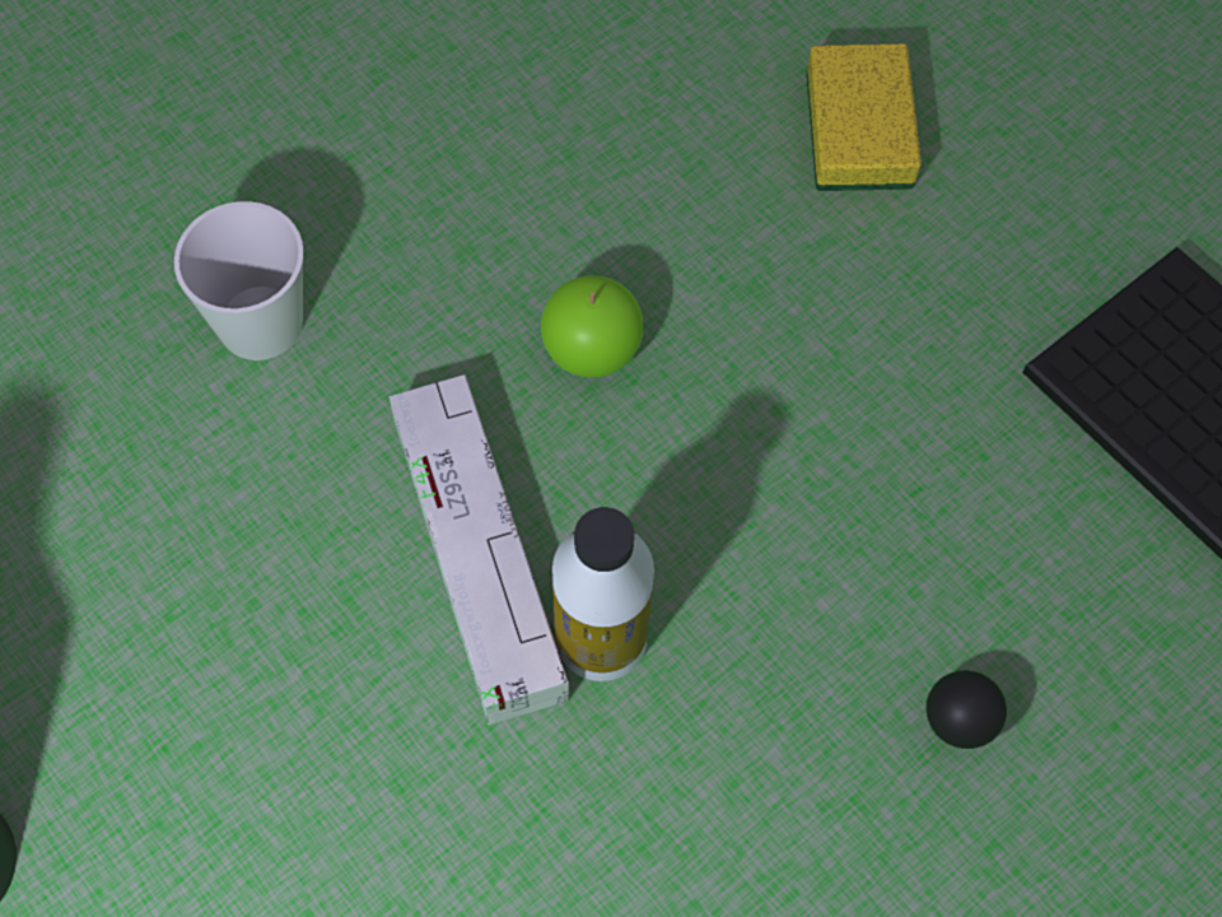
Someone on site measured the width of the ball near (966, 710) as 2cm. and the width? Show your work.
Actual size = 2.0 cm (your figure)
No estimate is needed, so the answer is 2.0 cm.
